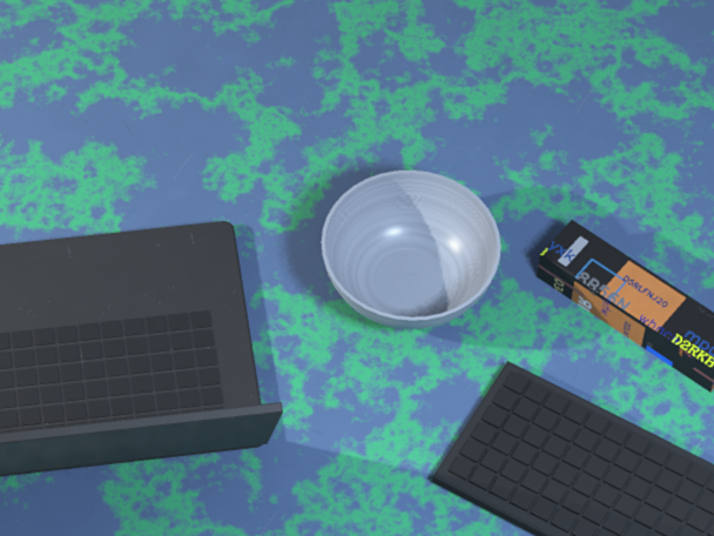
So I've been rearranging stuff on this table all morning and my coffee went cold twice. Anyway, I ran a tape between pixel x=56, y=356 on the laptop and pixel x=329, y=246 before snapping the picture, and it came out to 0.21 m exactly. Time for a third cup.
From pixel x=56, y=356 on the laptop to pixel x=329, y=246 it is 0.21 m.
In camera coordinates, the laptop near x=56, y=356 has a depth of 2.15 m.
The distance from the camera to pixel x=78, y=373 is 2.14 m.
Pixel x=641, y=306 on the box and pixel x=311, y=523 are 0.29 m apart.
